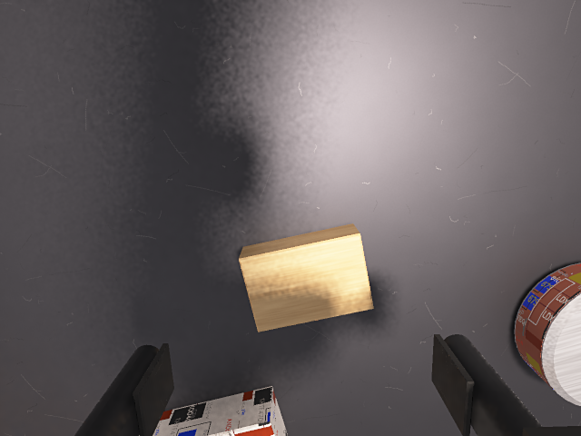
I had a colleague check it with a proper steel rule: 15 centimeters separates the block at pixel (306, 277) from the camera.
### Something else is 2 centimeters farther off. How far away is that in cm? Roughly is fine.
17 centimeters

